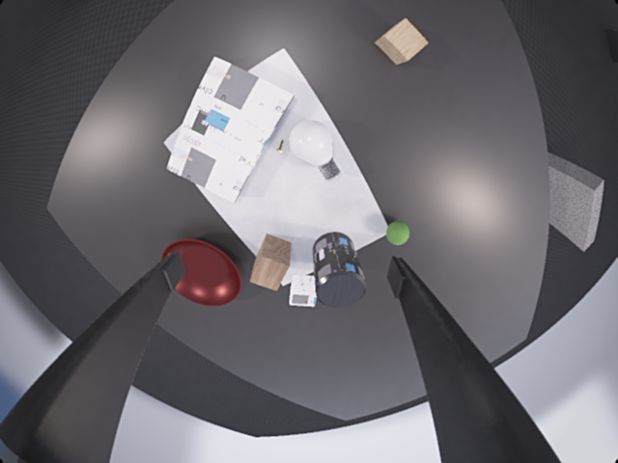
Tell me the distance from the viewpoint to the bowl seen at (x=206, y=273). Around 17.3 inches.
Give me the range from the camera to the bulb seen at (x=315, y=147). The depth is 10.9 inches.
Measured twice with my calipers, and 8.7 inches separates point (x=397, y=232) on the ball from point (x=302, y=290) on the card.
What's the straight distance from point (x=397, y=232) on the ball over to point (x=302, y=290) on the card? According to the information above, 8.7 inches.
